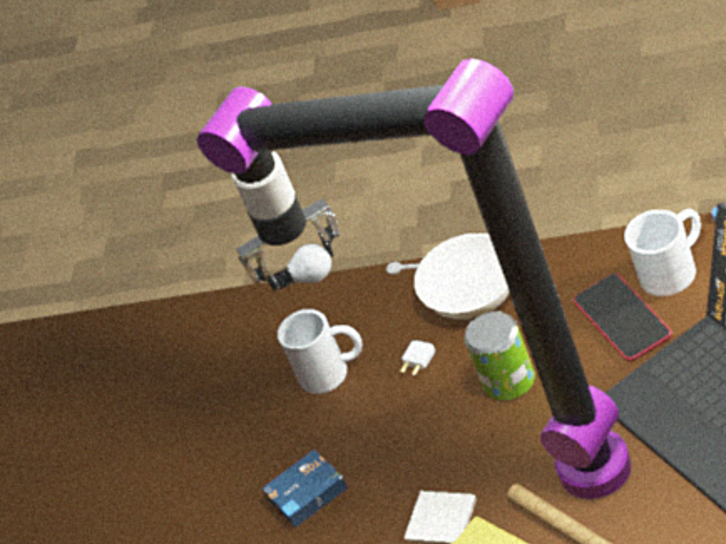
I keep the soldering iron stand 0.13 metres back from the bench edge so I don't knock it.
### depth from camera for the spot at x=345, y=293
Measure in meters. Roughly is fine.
4 metres.

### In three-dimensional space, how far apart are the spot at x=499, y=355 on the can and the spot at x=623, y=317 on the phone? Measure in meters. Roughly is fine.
0.2 metres.

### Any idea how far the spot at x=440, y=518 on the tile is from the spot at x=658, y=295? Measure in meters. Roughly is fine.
0.5 metres.

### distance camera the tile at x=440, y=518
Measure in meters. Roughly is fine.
3.6 metres.

